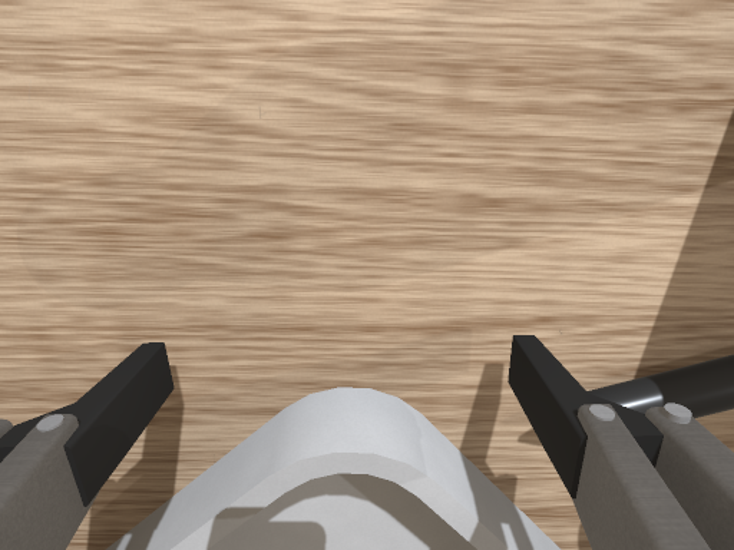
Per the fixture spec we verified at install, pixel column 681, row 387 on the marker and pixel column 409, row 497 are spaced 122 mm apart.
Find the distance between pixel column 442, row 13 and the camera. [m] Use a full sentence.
Measured from the camera, pixel column 442, row 13 is 0.13 m away.
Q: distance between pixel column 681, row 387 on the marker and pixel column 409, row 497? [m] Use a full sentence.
From pixel column 681, row 387 on the marker to pixel column 409, row 497 it is 0.122 m.
